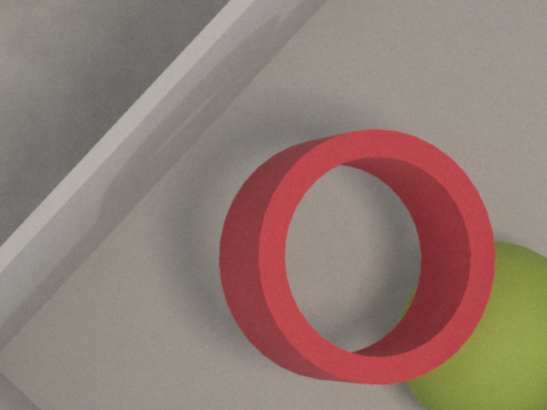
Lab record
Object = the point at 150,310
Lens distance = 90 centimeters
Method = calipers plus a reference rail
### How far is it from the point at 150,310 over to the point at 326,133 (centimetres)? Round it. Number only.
11

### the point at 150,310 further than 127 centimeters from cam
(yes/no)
no

